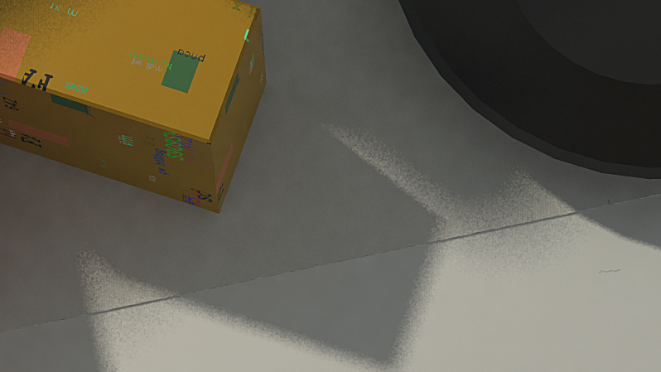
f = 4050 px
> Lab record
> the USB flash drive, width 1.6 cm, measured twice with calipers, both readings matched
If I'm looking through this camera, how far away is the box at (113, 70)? Roughly 99.1 cm.
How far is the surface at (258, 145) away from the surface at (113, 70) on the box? Somewhere around 6.9 cm.
